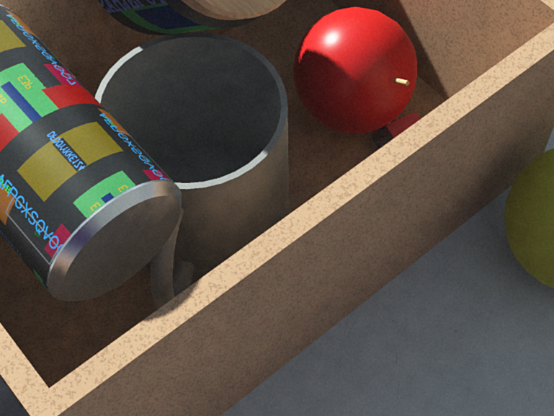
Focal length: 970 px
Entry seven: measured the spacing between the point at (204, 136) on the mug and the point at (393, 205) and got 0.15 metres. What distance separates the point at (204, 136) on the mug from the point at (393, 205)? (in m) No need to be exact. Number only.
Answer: 0.15
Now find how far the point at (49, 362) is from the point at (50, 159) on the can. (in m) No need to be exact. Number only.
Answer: 0.16
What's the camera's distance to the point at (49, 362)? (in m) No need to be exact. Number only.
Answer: 0.5
